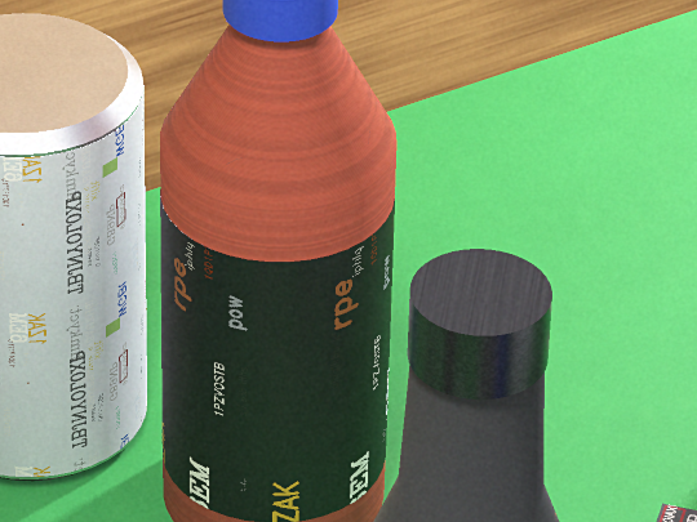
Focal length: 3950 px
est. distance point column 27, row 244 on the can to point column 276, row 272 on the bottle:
3 inches
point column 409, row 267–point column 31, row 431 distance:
6.1 inches
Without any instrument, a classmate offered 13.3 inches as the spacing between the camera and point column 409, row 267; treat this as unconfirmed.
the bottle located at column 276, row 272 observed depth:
41.1 inches
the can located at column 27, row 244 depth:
42.3 inches
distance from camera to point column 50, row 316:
43 inches
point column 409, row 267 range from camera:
47.9 inches
